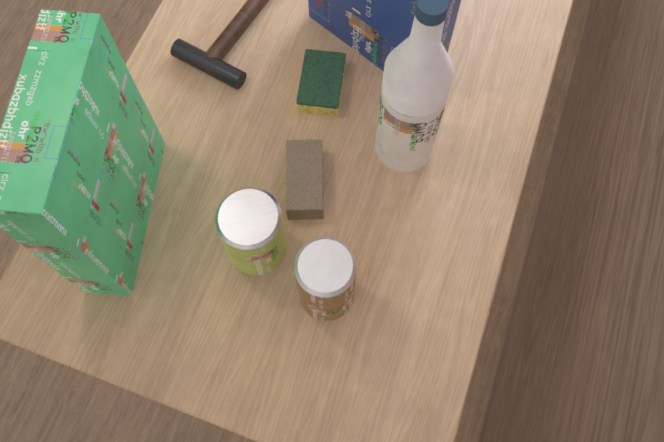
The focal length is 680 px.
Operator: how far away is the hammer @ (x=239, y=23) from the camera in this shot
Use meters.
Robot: 0.966 metres.
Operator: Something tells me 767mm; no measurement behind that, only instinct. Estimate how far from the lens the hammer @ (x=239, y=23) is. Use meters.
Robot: 0.966 metres.
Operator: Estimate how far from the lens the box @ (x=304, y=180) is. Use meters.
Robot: 0.852 metres.
